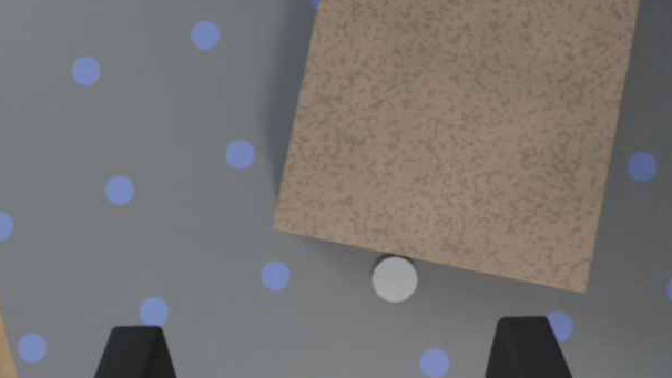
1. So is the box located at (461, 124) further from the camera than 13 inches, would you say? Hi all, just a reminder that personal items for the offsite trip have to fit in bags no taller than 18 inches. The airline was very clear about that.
No
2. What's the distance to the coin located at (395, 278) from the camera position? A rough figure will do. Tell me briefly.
Estimated at 10 inches.
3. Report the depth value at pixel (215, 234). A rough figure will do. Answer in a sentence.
I'd estimate 10 inches.
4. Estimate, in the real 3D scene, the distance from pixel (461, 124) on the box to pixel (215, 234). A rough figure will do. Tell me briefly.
Just about 5 inches.
